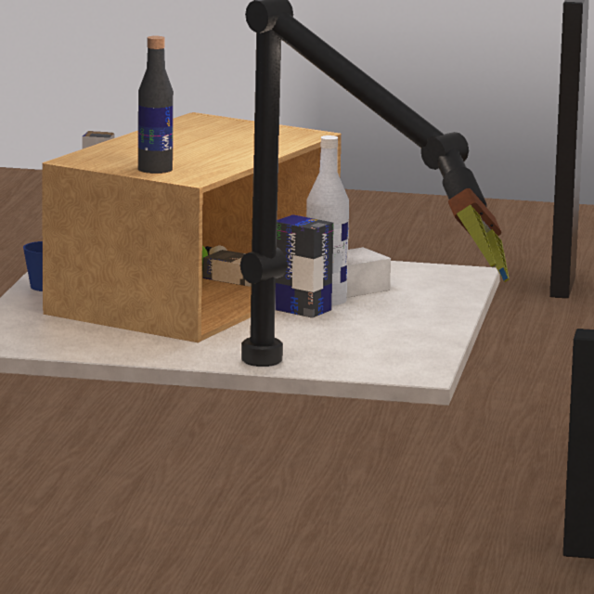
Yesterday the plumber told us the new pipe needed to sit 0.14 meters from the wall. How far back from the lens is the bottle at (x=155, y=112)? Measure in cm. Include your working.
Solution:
Actual size ~ 23.4 cm
Opposite edges: (155, 36), (155, 173)
Size in pixels = 173 - 36 = 137 px
Focal length ~ 2800 px
Depth = focal length * actual size / size in pixels = 2800 * 23.4 / 137 = 478.2 cm
